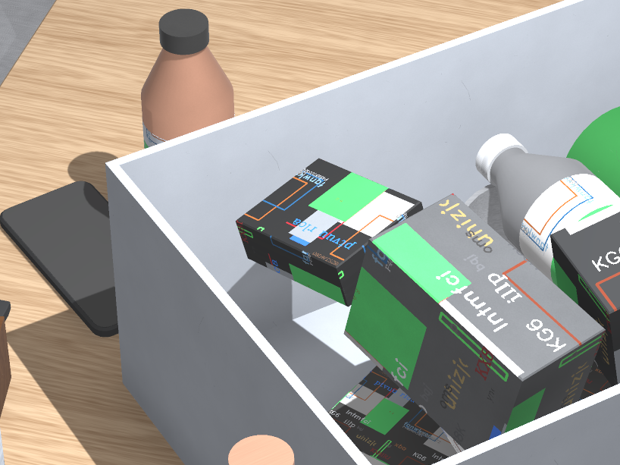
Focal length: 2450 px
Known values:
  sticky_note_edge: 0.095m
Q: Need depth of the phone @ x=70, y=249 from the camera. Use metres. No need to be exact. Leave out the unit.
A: 1.6
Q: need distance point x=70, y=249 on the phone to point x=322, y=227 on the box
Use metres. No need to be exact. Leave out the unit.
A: 0.3
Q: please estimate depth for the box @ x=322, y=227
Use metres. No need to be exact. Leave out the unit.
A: 1.4
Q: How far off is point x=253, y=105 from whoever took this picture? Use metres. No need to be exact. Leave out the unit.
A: 1.7
